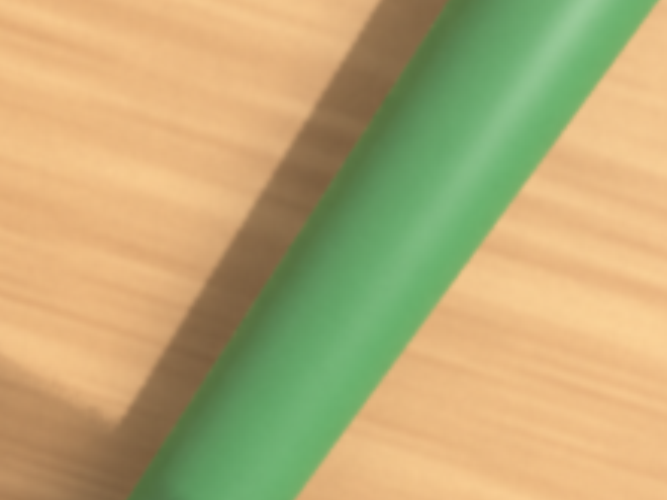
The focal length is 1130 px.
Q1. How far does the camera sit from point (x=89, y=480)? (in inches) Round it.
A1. ~5 in

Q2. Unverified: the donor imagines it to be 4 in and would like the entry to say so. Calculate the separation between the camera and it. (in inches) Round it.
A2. ~5 in

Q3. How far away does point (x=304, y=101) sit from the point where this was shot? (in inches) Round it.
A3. ~4 in

